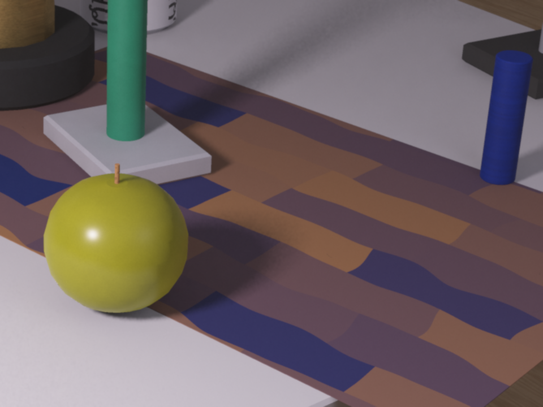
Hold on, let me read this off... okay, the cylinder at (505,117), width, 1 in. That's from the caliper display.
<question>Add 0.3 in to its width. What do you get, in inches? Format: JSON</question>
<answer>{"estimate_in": 1.3}</answer>
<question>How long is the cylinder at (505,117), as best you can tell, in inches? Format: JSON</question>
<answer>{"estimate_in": 3.8}</answer>
